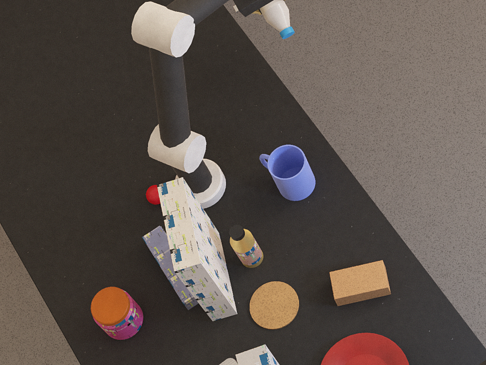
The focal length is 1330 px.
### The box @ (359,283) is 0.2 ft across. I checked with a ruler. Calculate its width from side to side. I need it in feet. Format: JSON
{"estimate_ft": 0.2}

